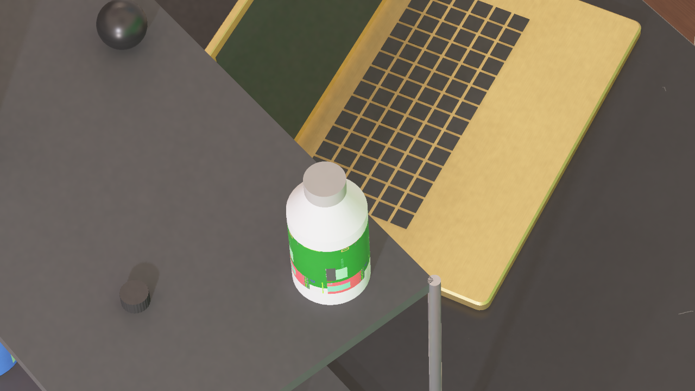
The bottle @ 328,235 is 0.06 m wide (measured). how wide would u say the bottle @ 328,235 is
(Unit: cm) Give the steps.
Physical size = 6.0 cm, as given
Answer: 6.0 cm
